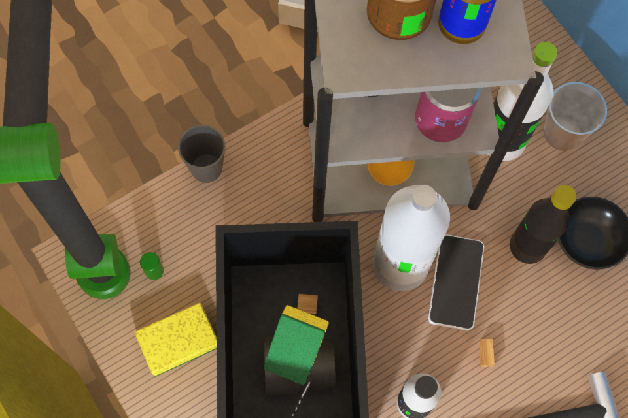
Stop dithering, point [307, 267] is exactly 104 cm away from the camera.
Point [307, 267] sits 104 cm from the camera.
